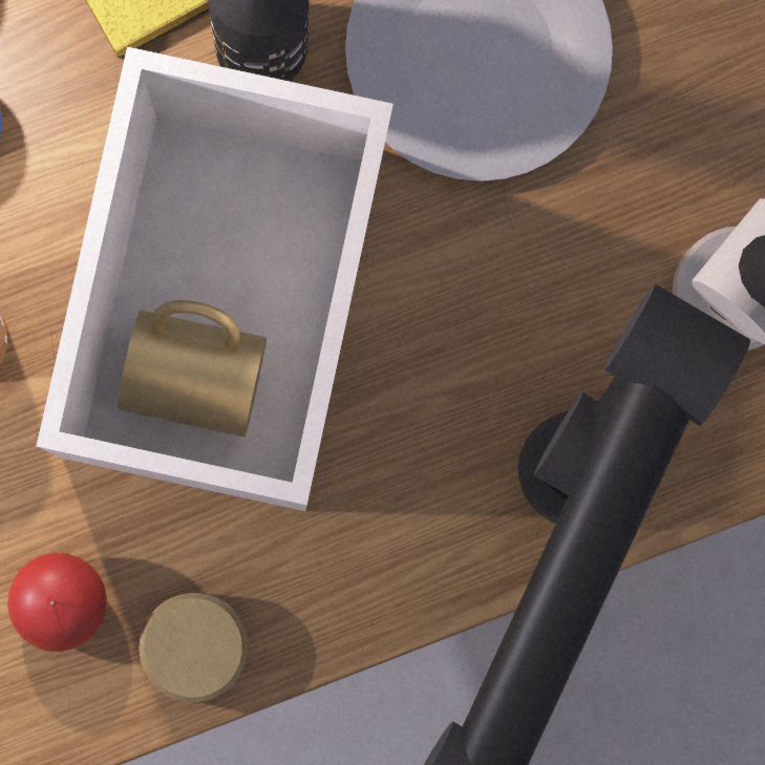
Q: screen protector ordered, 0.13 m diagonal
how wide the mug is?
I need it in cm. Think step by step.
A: Distance from the camera ≈ 208.5 cm
Edge pixels: (128, 349), (258, 377)
Size in the image = √((258 − 128)² + (377 − 349)²) = 133 px
Focal length ≈ 2690 px
Physical size = distance from the camera × size in the image / focal length = 208.5 × 133 / 2690 = 10.3 cm
